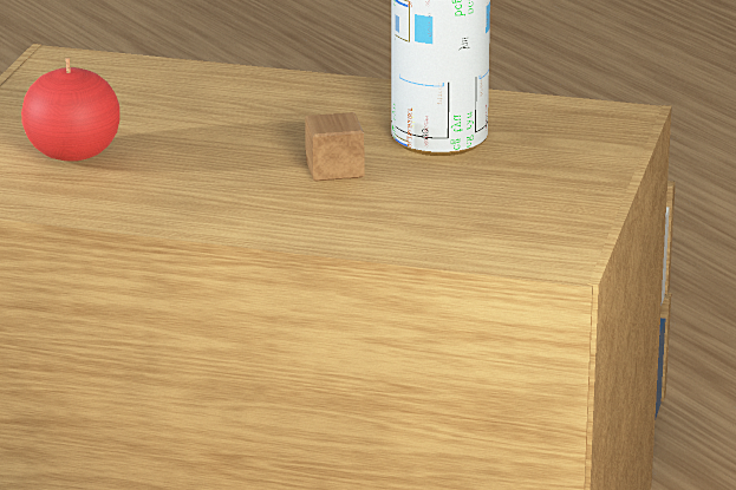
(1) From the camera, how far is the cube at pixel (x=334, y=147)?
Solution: 1.71 m.
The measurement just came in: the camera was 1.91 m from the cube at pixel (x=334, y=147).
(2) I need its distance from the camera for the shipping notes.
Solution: 1.91 m.
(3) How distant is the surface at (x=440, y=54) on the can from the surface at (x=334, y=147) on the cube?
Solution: 0.1 m.
